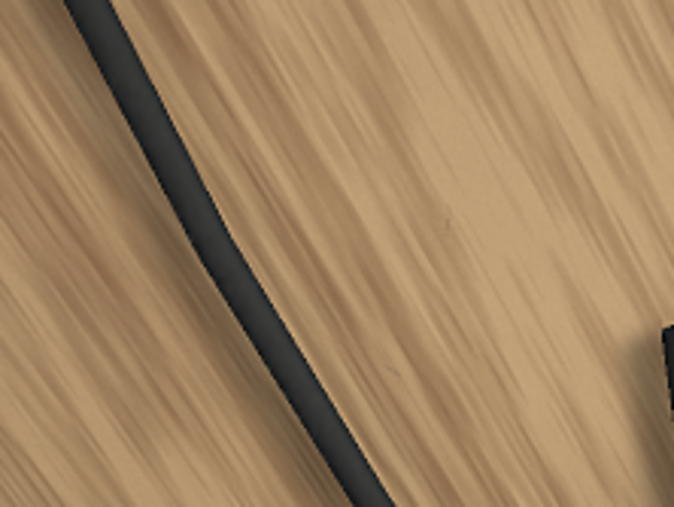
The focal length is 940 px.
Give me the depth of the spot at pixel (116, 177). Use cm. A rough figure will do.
I'd say 15 cm.
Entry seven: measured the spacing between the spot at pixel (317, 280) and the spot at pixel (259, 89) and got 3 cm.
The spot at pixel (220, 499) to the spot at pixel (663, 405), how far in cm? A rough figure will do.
7 cm
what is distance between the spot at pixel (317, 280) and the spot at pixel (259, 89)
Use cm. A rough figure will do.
Straight line: 3 cm.
